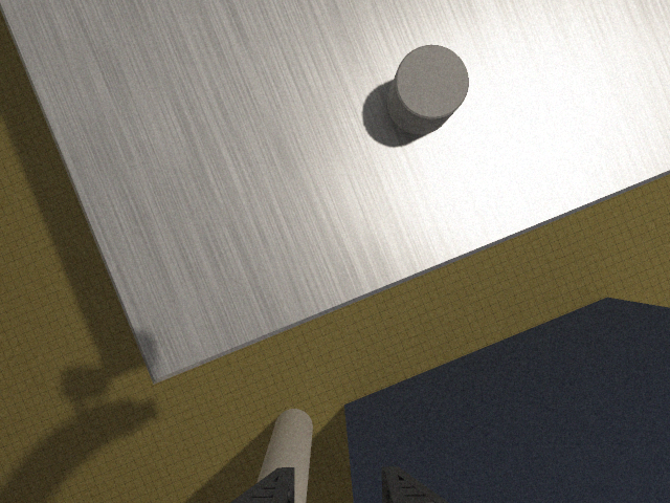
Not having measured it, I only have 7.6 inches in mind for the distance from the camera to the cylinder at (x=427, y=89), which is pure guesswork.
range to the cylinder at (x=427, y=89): 7.4 inches
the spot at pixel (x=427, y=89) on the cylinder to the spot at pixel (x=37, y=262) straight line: 47.5 inches
